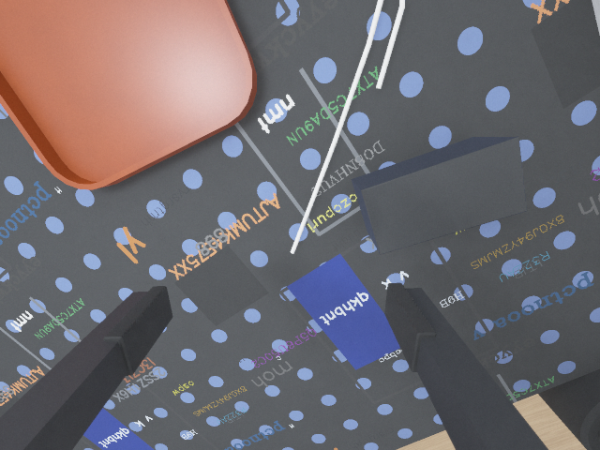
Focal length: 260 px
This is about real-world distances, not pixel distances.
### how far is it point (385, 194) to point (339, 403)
8 inches

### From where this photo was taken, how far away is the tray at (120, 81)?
6.2 inches

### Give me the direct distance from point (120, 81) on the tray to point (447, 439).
67.6 inches

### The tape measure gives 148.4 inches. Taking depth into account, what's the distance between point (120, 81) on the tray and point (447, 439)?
148.4 inches

